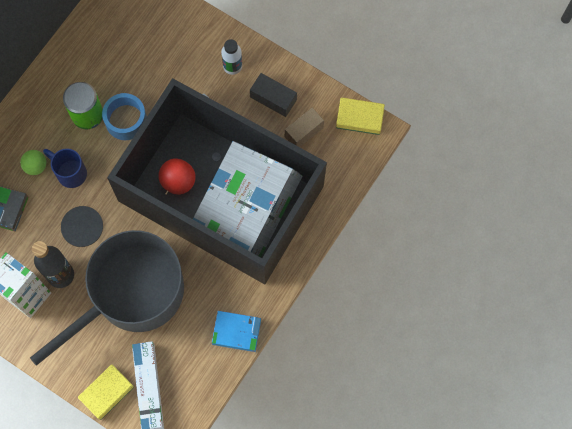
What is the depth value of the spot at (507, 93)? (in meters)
3.24
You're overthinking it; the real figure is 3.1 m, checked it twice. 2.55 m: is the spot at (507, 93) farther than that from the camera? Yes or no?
yes
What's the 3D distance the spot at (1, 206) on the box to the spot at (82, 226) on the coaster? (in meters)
0.17
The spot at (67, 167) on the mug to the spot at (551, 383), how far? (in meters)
1.35
